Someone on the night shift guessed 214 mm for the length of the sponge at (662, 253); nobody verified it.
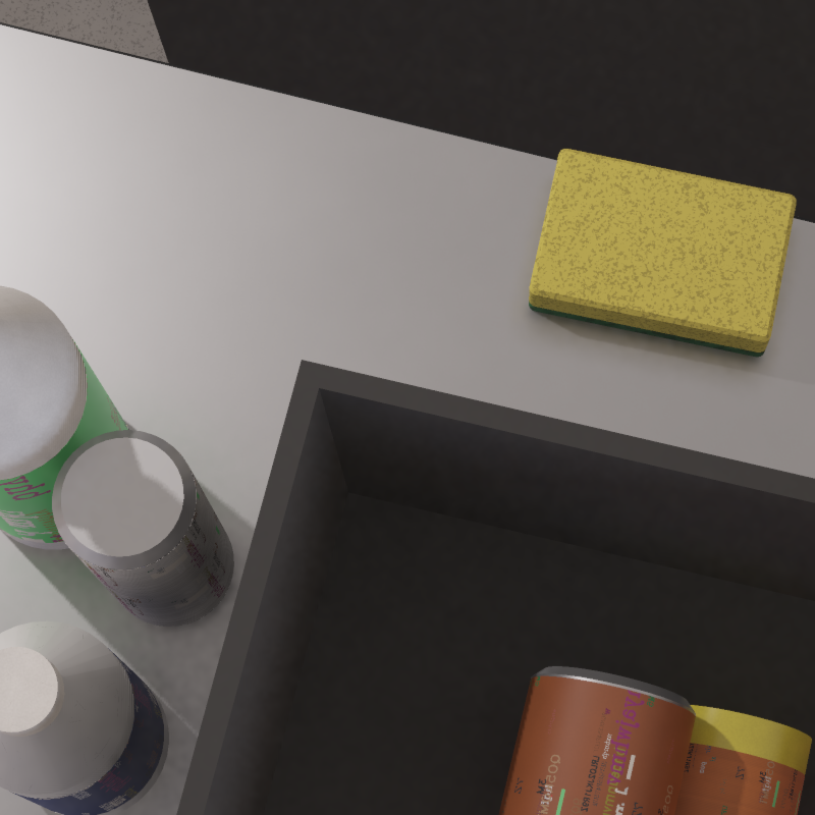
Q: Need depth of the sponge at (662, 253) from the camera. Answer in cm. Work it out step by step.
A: Actual size ≈ 10.6 cm
Opposite edges: (542, 228), (781, 277)
Size in the image = √((781 - 542)² + (277 - 228)²) = 244 px
Focal length ≈ 2250 px
Distance from the camera = focal length · actual size / size in the image = 2250 · 10.6 / 244 = 97.7 cm
